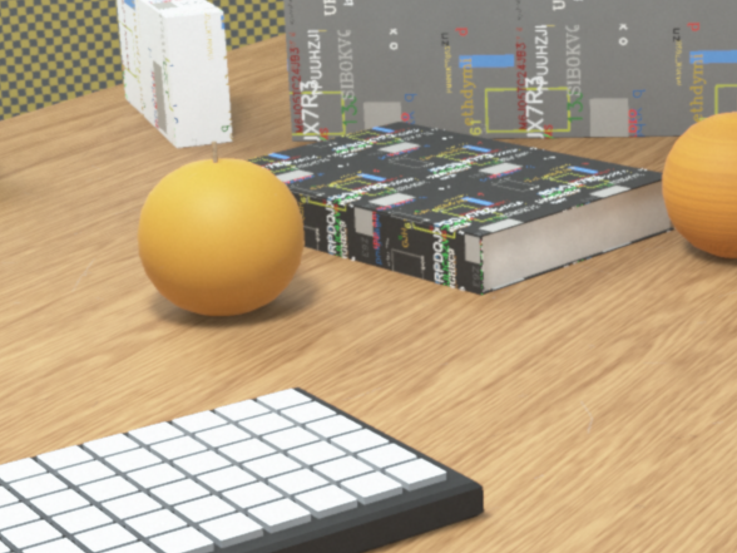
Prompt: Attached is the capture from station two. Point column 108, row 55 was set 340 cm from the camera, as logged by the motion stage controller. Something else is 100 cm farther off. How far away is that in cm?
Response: 440

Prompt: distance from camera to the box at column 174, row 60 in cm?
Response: 98.6

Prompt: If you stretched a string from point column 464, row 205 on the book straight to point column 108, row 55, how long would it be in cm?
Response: 268.6

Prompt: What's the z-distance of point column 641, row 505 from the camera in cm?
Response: 55.5

